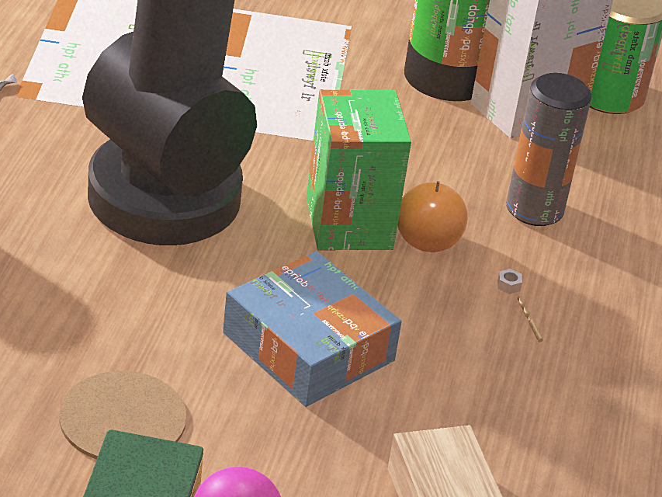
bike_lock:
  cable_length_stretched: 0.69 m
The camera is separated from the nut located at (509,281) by 1.51 m.
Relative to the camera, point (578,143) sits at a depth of 1.54 m.
